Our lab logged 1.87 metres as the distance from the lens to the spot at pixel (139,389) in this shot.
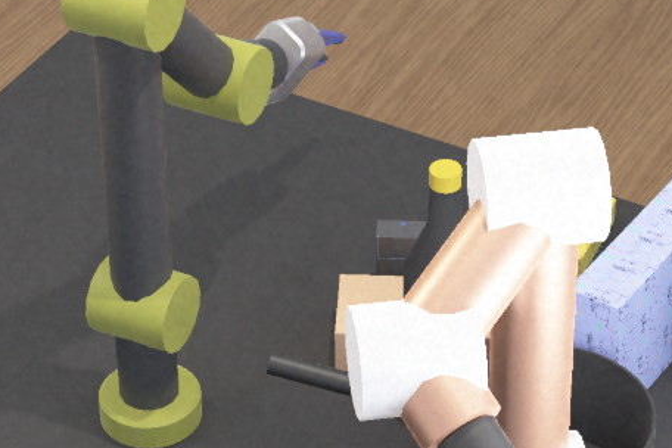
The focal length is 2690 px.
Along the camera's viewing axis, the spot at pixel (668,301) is 1.9 metres out.
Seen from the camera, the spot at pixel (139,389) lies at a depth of 1.87 metres.
